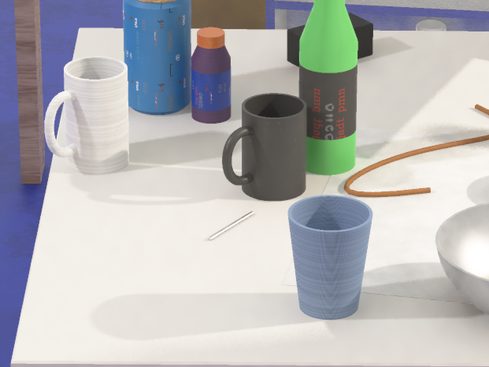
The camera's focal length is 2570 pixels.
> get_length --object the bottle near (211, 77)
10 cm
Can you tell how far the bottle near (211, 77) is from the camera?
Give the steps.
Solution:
Real span = 10.0 cm (from the question)
Edges: (211, 27), (211, 123)
Span in pixels = 123 - 27 = 96 px
Distance = focal length × real span / span in pixels = 2570 × 10.0 / 96 = 267.7 cm
